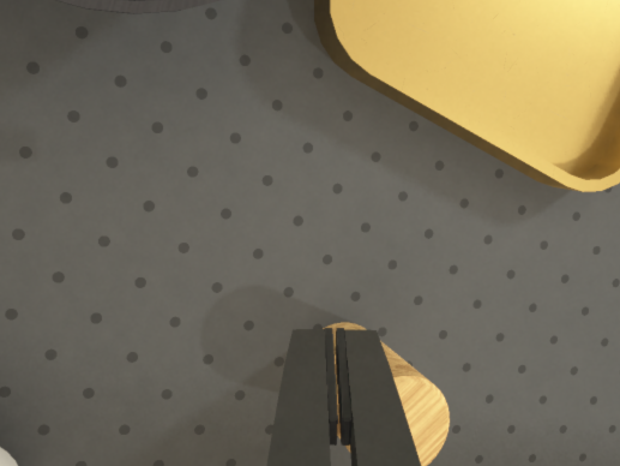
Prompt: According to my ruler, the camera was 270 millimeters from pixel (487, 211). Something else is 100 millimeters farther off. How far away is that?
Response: 370 millimeters.

